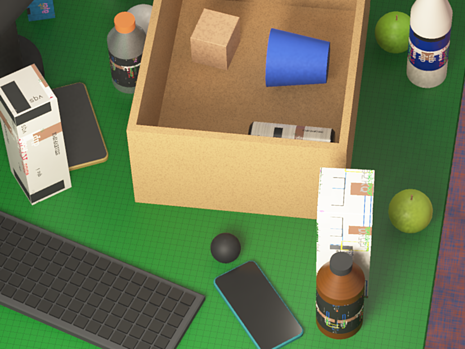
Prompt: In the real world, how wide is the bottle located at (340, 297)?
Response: The true width of the bottle located at (340, 297) is 0.06 metres.

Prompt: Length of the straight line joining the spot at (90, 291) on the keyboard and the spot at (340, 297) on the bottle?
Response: The 3D distance between the spot at (90, 291) on the keyboard and the spot at (340, 297) on the bottle comes to 0.36 metres.

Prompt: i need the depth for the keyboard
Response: The depth at the keyboard is 2.62 metres.

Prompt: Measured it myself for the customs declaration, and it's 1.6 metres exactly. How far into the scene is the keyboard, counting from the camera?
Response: In camera coordinates, the keyboard has a depth of 1.6 metres.

